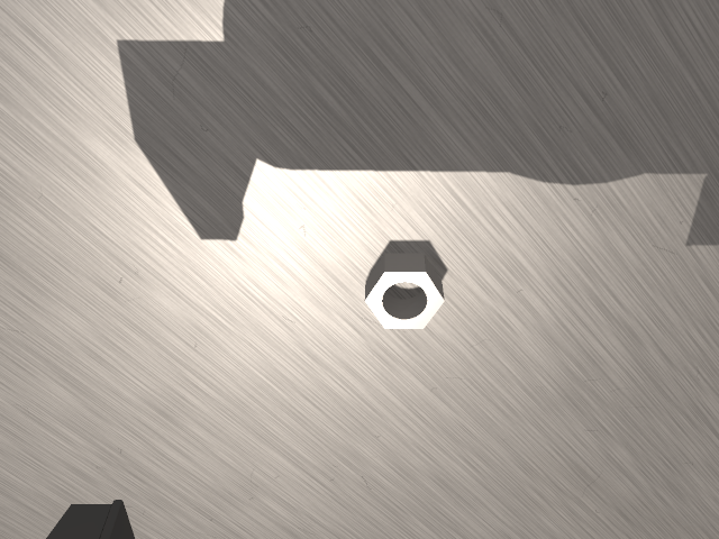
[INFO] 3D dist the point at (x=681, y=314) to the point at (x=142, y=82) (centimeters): 13.7
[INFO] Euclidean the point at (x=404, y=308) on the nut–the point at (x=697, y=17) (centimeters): 8.7
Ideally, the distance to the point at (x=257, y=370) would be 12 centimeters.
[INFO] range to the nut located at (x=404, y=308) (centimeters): 16.8
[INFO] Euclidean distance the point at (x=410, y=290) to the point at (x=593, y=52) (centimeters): 6.7
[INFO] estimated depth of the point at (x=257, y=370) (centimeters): 18.5
